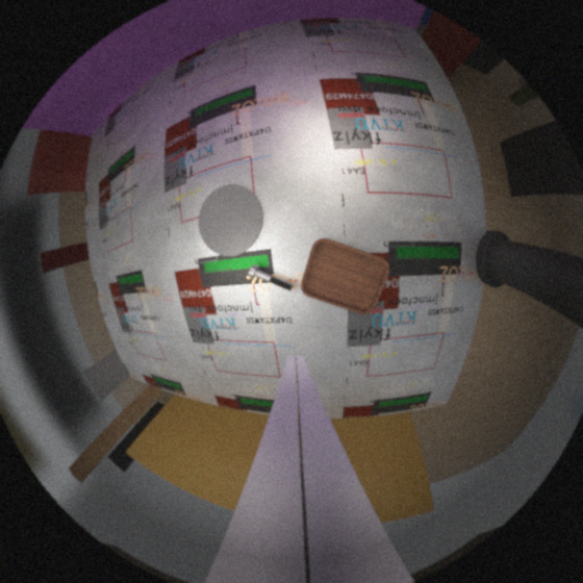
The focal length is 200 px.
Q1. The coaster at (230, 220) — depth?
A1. 251 mm

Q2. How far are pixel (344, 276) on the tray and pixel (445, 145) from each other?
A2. 260 mm

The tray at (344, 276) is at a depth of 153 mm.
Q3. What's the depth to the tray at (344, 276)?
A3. 153 mm

